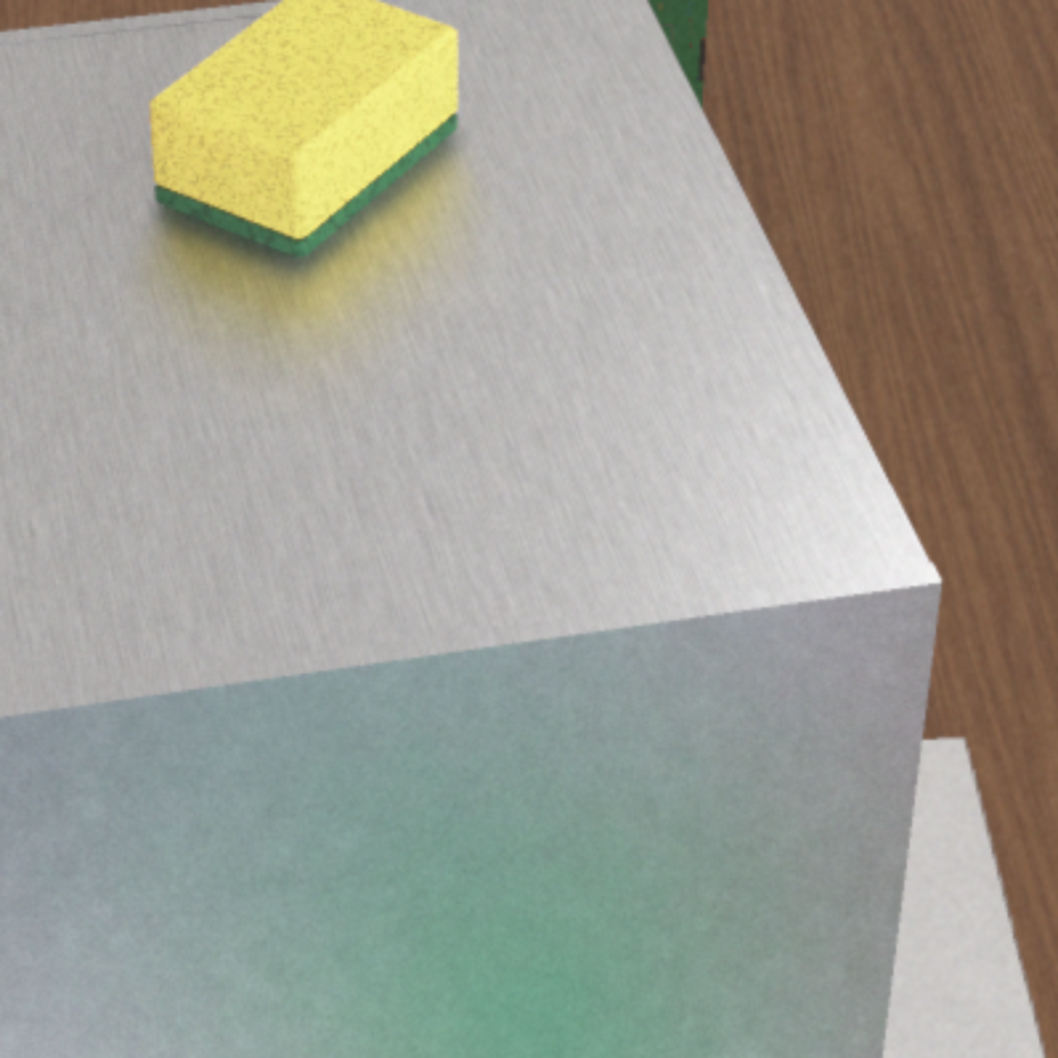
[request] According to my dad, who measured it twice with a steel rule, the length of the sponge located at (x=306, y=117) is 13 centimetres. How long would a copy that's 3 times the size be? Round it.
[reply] 39 centimetres
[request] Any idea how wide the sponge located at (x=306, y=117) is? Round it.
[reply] approximately 9 centimetres
